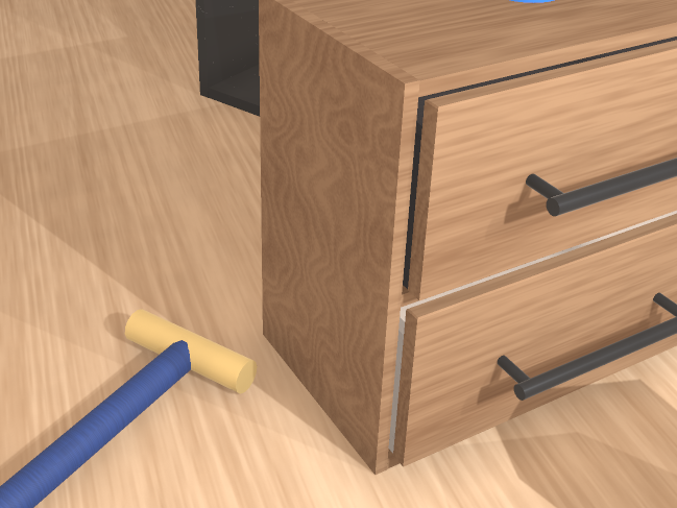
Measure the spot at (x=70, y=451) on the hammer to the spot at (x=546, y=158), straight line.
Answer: Roughly 36.1 centimeters
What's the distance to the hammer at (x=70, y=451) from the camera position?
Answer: Roughly 61.3 centimeters
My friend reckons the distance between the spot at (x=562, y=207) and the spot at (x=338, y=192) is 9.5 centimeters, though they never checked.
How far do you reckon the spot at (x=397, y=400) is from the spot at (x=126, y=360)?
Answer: Roughly 23.4 centimeters
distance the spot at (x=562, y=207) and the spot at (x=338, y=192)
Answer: Roughly 13.7 centimeters
